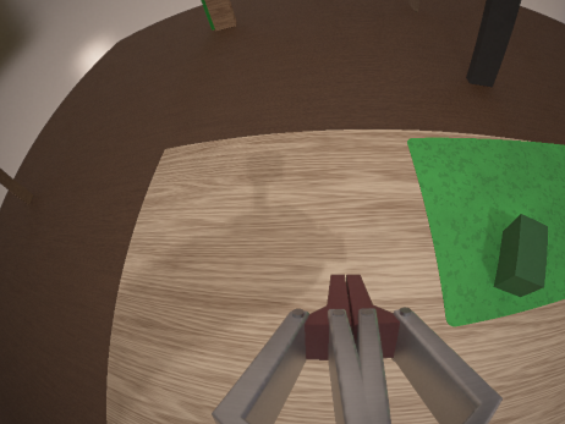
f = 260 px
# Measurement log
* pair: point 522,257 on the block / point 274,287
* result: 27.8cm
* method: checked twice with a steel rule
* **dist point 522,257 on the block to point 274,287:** 27.8cm
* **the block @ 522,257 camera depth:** 18.8cm
